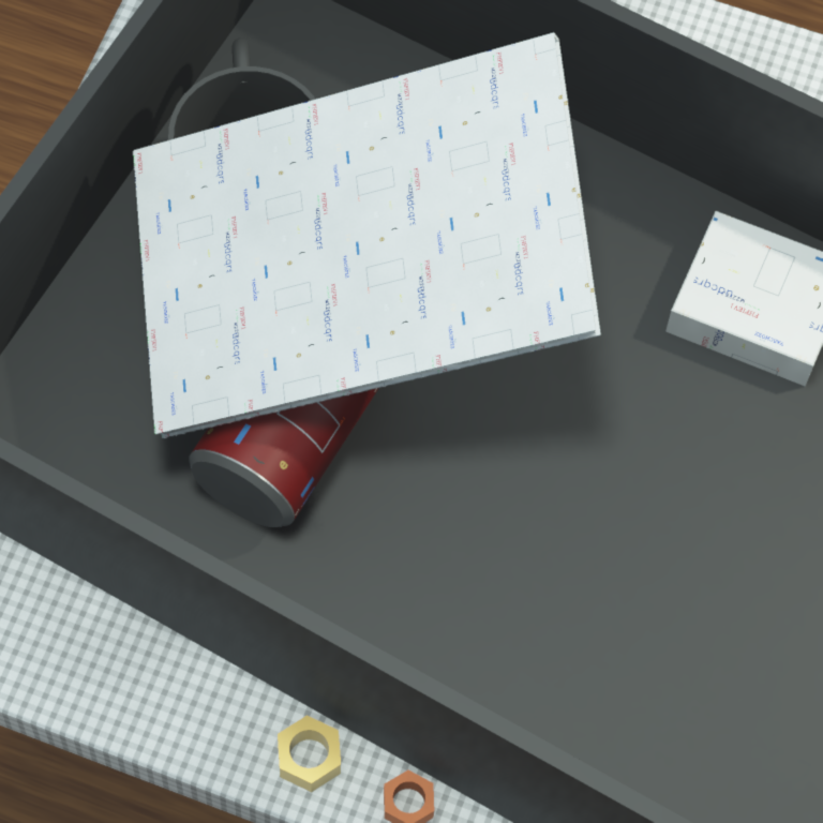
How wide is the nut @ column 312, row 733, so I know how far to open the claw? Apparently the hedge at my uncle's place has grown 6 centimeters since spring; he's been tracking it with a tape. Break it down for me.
Depth ≈ 134.5 cm
Opposite edges: (278, 755), (339, 751)
Apparent span = √((339 - 278)² + (755 - 751)²) = 61 px
Focal length ≈ 2580 px
Physical span = depth · apparent span / focal length = 134.5 · 61 / 2580 = 3.2 cm
